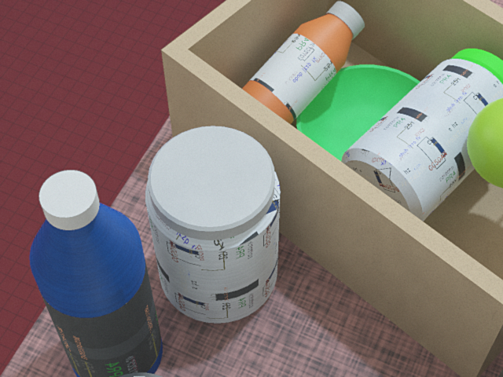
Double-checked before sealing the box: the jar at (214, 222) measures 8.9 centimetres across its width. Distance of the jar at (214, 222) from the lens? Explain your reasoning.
Real span ≈ 8.9 cm (from the question)
Endpoints: (150, 225), (278, 225)
Span in the image = 278 − 150 = 128 px
Focal length ≈ 940 px
Depth = focal length × real span / span in the image = 940 × 8.9 / 128 = 65.4 cm
